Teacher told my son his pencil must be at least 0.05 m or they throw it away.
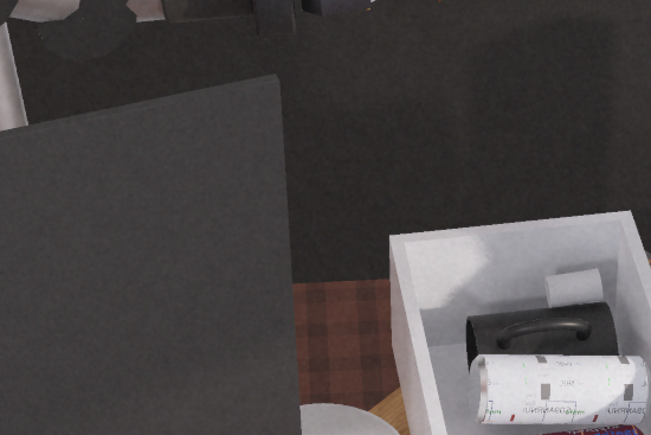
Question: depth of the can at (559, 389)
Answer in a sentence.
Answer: In camera coordinates, the can at (559, 389) has a depth of 1.74 m.

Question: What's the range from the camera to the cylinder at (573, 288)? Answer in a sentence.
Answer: The z-distance from the camera to the cylinder at (573, 288) is 1.85 m.

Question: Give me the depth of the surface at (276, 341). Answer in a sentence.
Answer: Measured from the camera, the surface at (276, 341) is 1.51 m away.

